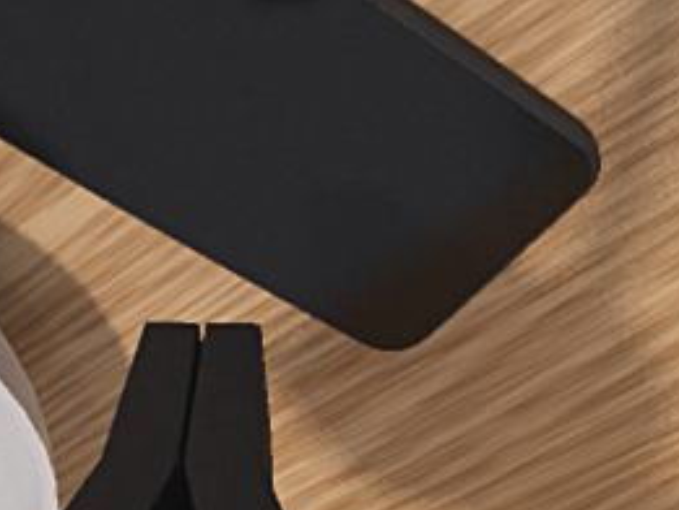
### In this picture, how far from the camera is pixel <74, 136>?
Approx. 20.6 cm

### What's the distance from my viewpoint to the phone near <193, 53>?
Approx. 19.4 cm

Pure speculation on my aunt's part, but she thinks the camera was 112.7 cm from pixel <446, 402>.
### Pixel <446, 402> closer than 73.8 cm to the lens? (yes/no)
Yes

